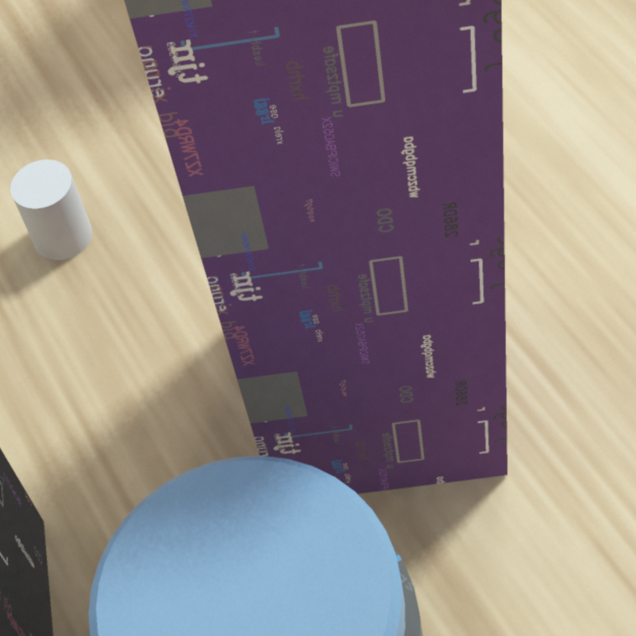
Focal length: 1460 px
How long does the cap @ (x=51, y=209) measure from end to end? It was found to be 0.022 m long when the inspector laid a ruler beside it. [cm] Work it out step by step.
True size = 2.2 cm (from the question)
There's nothing to calculate: the length is 2.2 cm.
